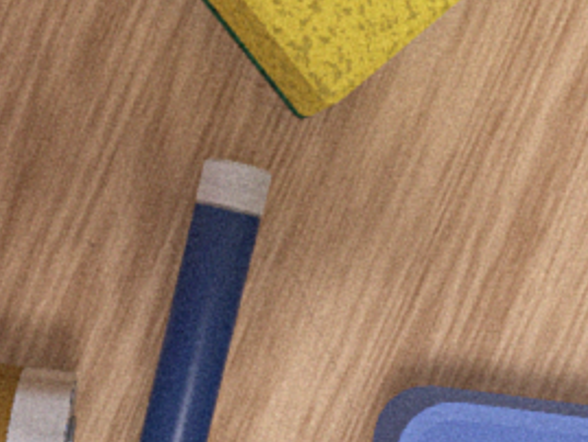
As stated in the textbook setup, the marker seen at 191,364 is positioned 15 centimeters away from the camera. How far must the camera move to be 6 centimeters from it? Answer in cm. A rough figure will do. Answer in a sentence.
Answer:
It works out to 9 centimeters.
